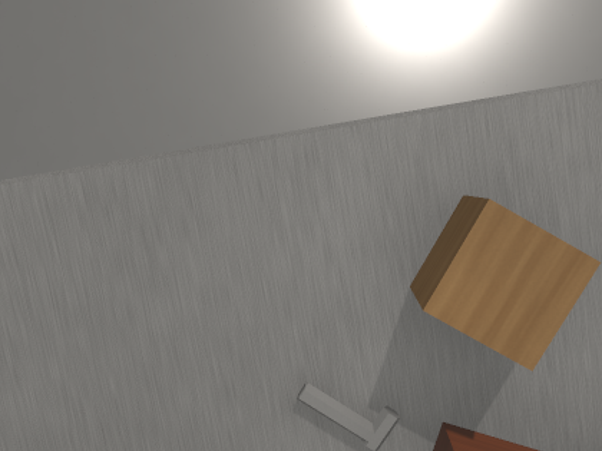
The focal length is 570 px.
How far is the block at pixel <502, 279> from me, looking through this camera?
0.167 metres
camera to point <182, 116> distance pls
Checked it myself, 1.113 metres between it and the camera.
1.113 metres
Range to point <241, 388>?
0.218 metres
